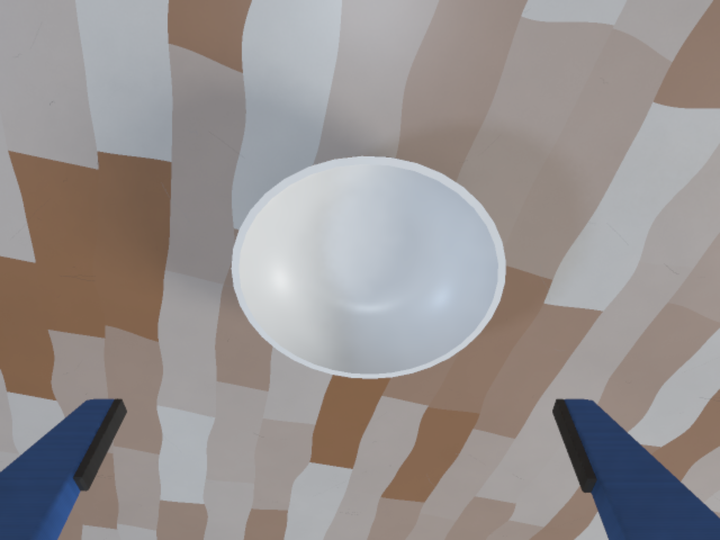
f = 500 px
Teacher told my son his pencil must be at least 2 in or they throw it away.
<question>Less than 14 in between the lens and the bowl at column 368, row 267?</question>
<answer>Yes</answer>
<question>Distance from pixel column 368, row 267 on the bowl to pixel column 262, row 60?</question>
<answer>3.9 in</answer>
